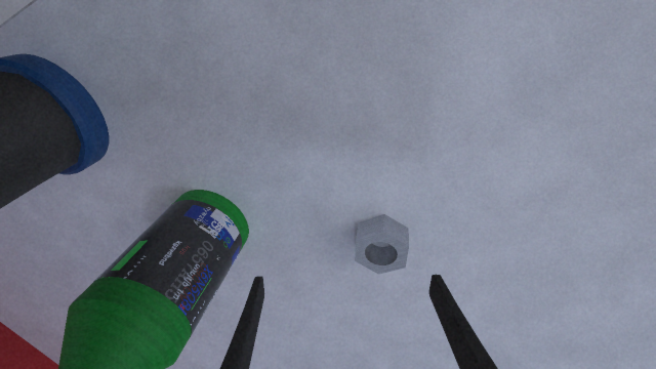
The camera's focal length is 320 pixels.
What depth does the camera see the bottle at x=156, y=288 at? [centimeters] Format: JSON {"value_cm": 18.6}
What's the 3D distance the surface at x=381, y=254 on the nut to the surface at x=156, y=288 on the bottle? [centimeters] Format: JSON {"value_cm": 15.8}
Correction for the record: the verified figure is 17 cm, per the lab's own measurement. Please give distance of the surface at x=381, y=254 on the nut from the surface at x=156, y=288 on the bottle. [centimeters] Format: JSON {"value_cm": 17}
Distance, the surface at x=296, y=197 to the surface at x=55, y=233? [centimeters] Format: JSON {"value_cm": 30.2}
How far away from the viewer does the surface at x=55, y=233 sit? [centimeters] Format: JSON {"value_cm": 36}
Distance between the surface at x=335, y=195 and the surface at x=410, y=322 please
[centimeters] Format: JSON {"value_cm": 17}
